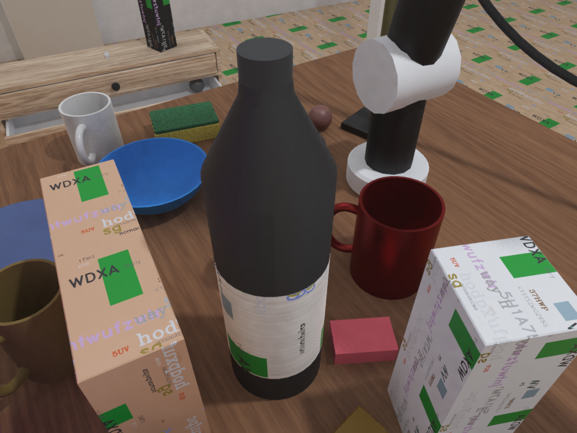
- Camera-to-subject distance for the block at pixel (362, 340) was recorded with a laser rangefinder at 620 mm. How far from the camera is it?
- The answer is 620 mm.
